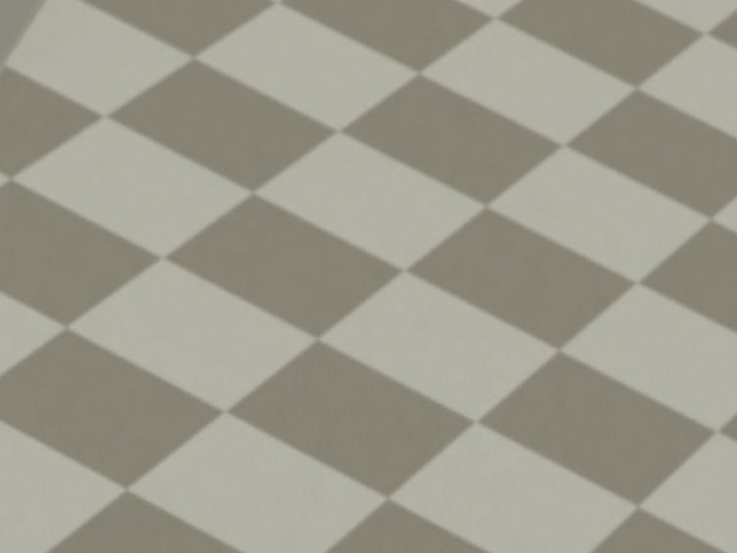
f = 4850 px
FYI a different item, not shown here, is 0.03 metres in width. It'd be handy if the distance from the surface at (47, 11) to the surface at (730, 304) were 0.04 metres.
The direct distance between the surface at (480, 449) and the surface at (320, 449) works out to 0.05 metres.
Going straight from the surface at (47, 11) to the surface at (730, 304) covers 0.22 metres.
